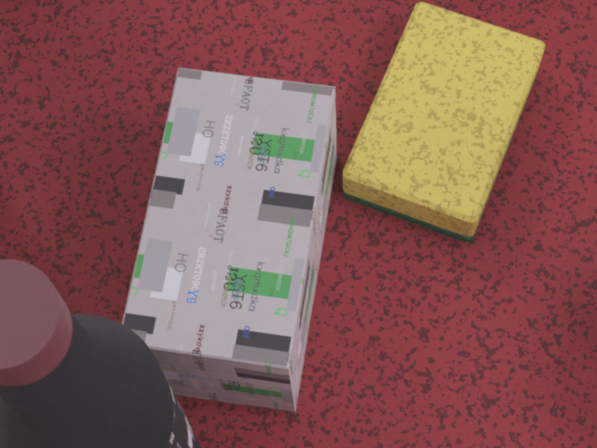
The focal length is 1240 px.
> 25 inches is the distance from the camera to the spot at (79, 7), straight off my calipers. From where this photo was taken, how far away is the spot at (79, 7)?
25 inches
